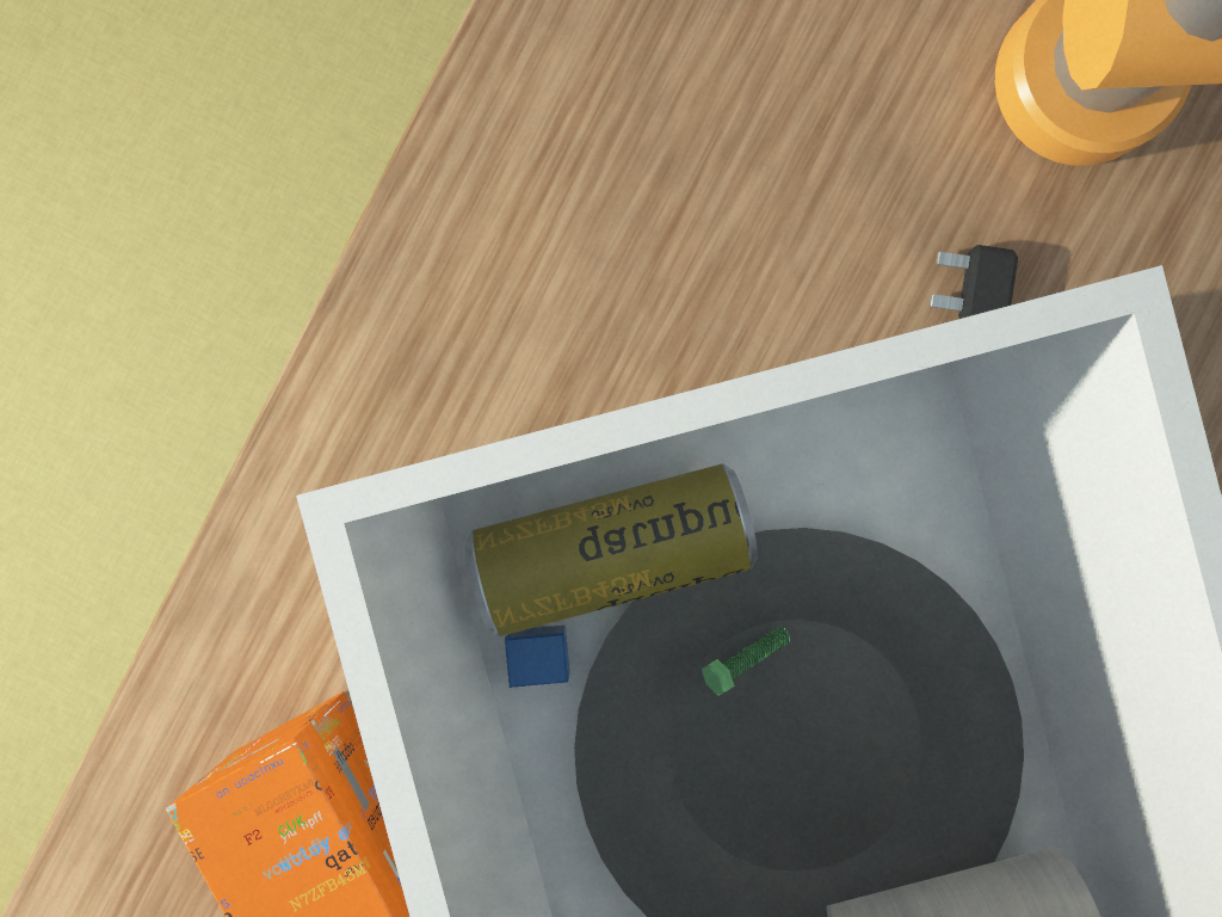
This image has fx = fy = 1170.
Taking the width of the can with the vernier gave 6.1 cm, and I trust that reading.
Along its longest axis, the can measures 15.7 cm.
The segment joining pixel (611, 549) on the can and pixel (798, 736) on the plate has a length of 18.5 cm.
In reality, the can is 6.1 cm wide.
